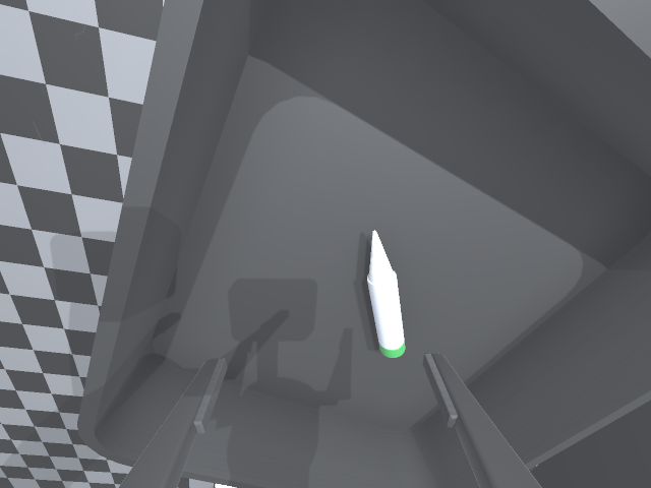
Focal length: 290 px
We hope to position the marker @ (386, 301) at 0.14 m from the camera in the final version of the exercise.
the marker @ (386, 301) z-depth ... 0.17 m
